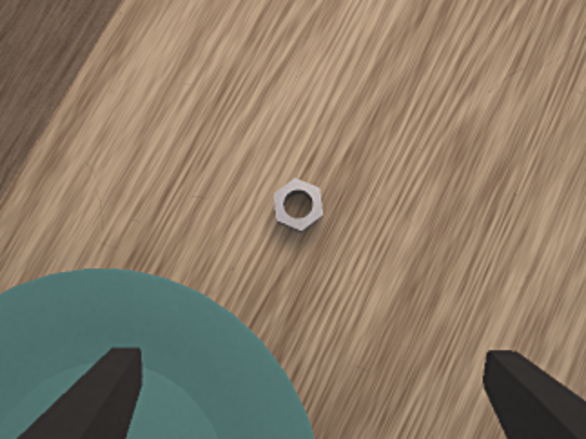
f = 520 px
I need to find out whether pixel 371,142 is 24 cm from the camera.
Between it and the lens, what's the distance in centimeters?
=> 30.3
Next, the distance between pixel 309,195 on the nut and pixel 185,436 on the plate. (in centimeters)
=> 14.4
